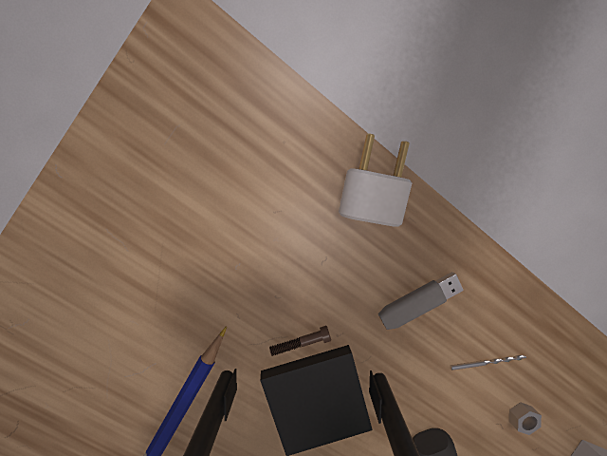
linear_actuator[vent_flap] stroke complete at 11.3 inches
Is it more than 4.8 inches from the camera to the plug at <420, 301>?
Yes
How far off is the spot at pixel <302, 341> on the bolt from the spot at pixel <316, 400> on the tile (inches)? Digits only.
1.5
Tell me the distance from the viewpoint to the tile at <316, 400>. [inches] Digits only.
7.4
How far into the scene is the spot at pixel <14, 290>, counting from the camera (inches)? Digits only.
6.7
